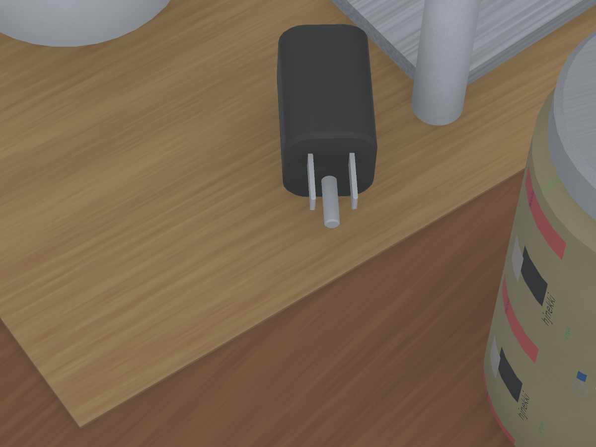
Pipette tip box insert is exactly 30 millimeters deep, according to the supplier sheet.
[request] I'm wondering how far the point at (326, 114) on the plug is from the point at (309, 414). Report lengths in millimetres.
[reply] roughly 92 millimeters
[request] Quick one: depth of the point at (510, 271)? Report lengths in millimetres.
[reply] The point at (510, 271) sits about 561 millimeters away.
